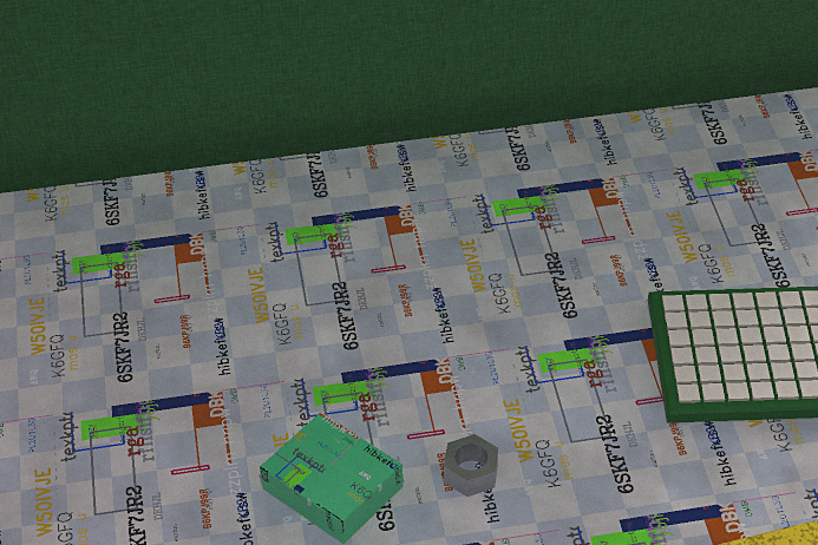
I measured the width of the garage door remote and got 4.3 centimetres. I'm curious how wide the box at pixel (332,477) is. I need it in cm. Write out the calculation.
Depth ≈ 118.1 cm
Endpoints: (284, 443), (379, 509)
Size in the image = √((379 − 284)² + (509 − 443)²) = 116 px
Focal length ≈ 1600 px
True size = depth × size in the image ÷ focal length = 118.1 × 116 ÷ 1600 = 8.6 cm
